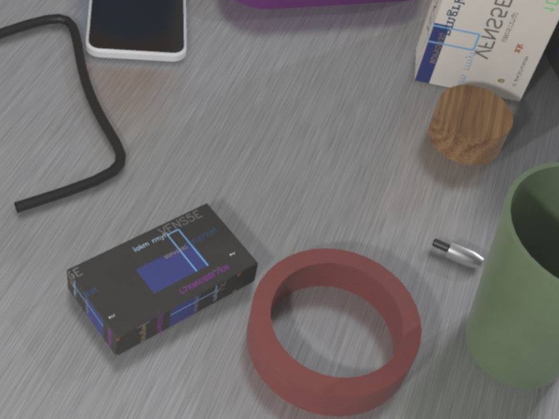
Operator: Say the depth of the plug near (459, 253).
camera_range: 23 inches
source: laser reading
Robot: 23 inches
